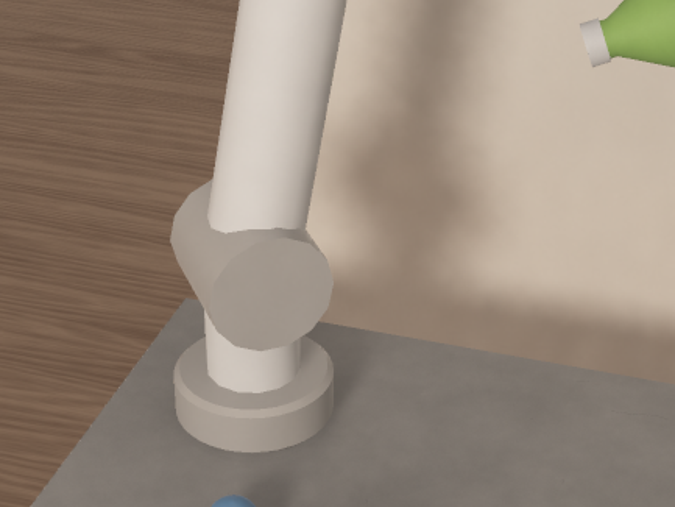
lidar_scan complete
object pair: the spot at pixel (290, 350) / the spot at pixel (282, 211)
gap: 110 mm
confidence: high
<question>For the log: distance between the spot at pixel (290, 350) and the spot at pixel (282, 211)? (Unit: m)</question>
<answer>0.11 metres</answer>
